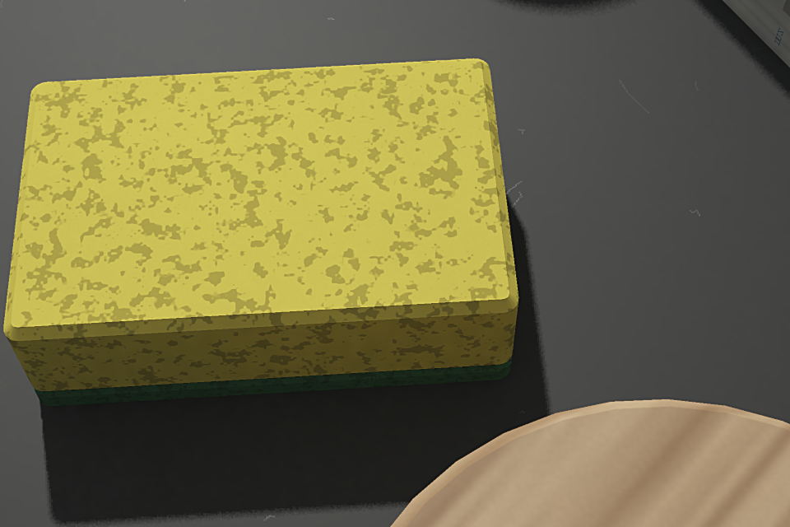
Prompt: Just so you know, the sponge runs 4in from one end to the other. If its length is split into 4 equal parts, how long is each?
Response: 1in

